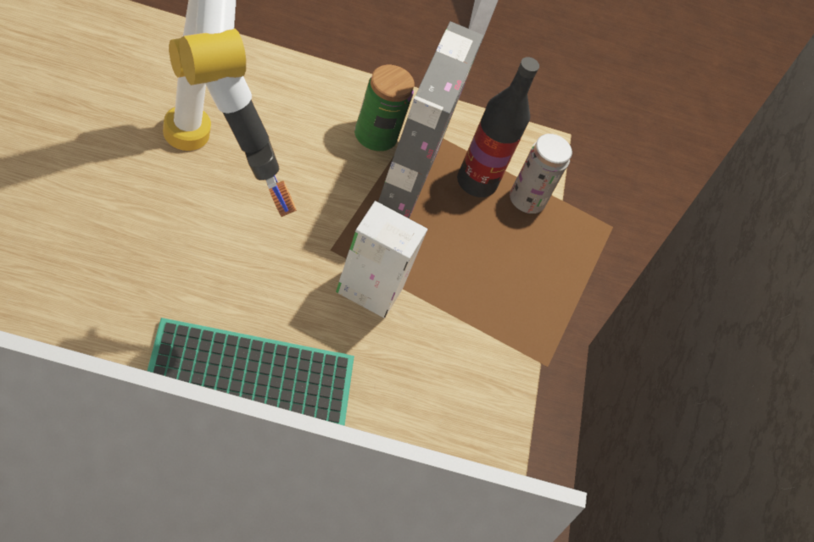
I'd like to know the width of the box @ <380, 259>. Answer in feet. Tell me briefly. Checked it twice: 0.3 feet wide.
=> 0.3 feet
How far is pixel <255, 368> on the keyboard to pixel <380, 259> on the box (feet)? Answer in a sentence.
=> I get 0.8 feet.
